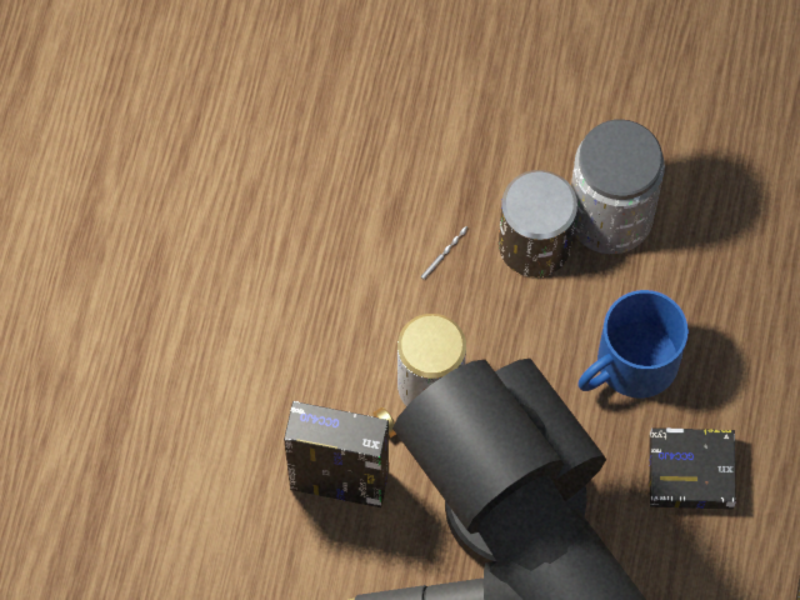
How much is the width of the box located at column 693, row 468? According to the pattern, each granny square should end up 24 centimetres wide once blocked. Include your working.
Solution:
Depth ≈ 268.2 cm
Edge pixels: (650, 468), (734, 468)
Size in pixels = 734 - 650 = 84 px
Focal length ≈ 2750 px
Real size = depth · size in pixels / focal length = 268.2 · 84 / 2750 = 8.2 cm
